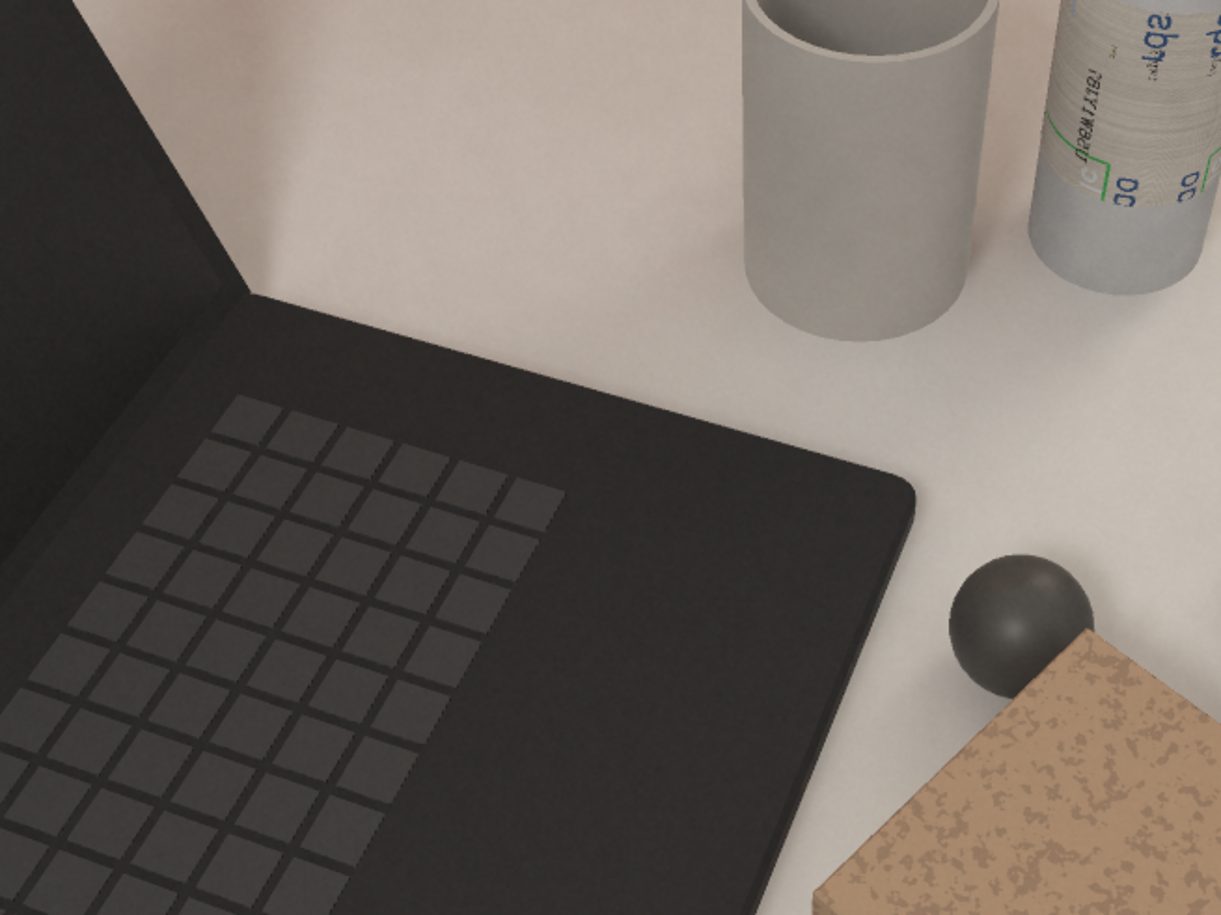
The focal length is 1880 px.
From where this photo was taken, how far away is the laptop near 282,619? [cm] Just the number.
52.8
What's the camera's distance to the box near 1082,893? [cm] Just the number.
43.8
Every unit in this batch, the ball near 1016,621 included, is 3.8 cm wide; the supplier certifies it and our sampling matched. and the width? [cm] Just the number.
3.8
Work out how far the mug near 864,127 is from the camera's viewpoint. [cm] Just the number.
55.1
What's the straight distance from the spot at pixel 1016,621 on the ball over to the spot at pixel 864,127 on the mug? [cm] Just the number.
15.3
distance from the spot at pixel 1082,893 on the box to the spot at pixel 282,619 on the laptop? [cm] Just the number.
23.7
